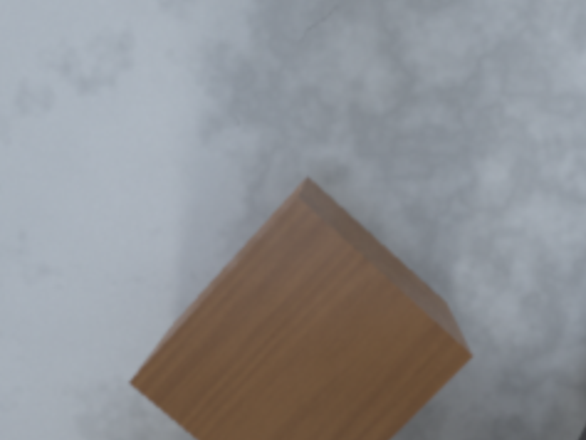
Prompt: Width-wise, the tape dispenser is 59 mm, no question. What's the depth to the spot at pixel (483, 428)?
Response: 166 mm

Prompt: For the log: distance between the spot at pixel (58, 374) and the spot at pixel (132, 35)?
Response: 70 mm

